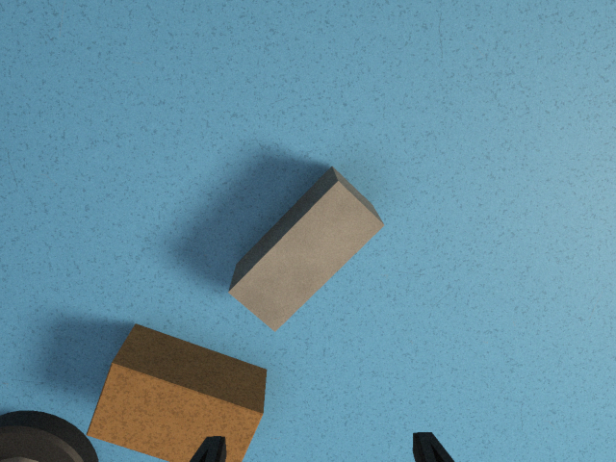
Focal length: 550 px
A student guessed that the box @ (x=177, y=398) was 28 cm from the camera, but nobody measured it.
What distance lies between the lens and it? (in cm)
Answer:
32 cm
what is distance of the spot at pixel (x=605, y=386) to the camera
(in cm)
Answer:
38.5 cm
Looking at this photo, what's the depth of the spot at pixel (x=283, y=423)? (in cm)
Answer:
38.6 cm
